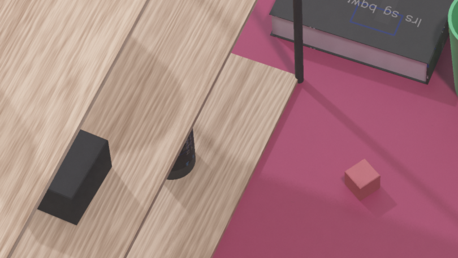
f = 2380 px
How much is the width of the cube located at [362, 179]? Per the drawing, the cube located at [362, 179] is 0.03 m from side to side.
0.03 m
